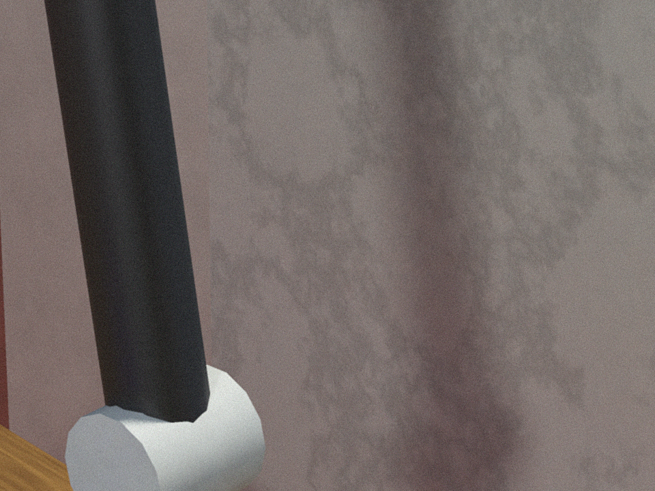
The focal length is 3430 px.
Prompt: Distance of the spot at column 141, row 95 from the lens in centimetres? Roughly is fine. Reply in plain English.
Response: Estimated at 129 cm.

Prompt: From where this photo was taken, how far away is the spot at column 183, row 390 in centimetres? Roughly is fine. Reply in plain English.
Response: 133 cm or so.

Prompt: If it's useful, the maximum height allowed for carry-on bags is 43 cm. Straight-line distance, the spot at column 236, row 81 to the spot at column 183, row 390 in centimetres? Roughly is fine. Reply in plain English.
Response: Around 58 cm.

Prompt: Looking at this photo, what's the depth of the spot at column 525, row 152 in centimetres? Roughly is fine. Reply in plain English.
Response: Close to 172 cm.

